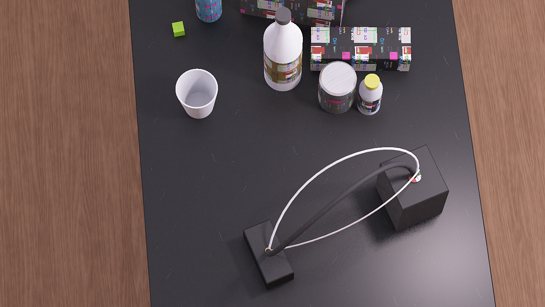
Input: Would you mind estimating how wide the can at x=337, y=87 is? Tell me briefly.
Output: Around 0.2 feet across.
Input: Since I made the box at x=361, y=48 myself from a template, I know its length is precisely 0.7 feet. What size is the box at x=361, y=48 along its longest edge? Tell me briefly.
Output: 0.7 feet end to end.
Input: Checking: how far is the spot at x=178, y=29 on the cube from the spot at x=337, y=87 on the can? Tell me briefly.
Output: Straight line: 1.3 feet.
